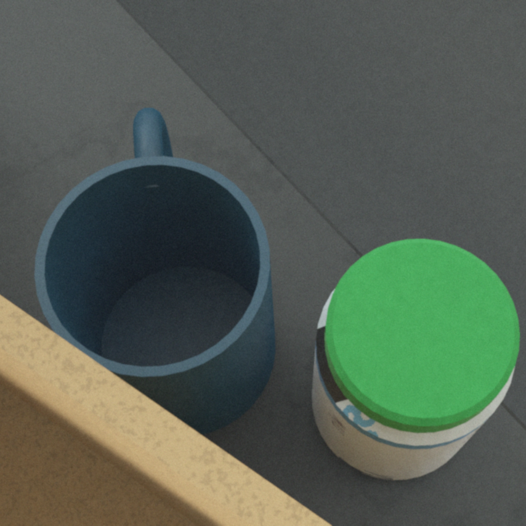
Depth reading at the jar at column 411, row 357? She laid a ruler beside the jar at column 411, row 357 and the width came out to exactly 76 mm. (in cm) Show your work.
Actual size = 7.6 cm (given)
Opposite edges: (315, 346), (512, 374)
Size in pixels = sqrt((512 - 315)^2 + (374 - 346)^2) = 199 px
Focal length: about 1010 px
Distance from the camera = focal length * actual size / size in pixels = 1010 * 7.6 / 199 = 38.6 cm
